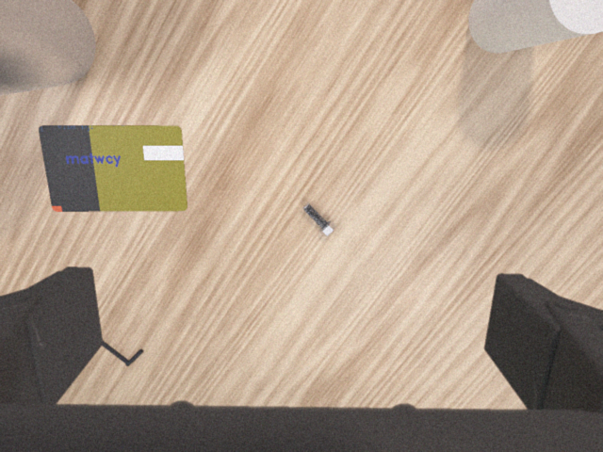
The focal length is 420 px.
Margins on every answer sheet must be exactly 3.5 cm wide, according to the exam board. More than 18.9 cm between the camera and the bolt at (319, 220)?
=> Yes
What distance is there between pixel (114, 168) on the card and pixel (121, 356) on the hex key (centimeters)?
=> 13.5 cm
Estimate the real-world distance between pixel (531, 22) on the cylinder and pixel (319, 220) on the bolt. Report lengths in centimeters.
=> 15.2 cm
